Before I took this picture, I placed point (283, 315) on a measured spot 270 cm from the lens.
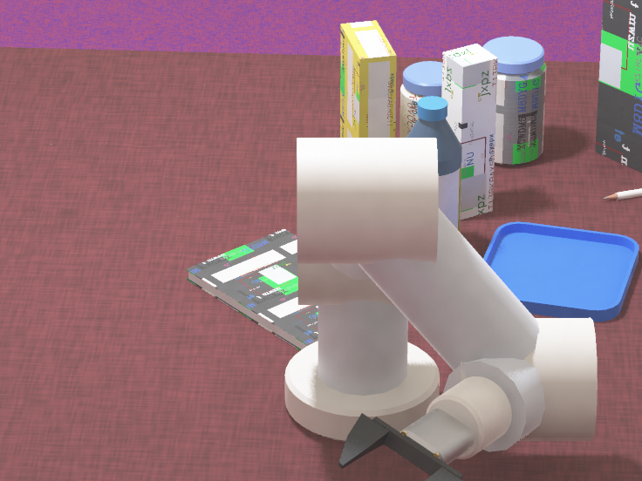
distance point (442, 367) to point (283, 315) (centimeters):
16
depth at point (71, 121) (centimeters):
306
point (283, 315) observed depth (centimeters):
270
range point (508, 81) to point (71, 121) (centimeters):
46
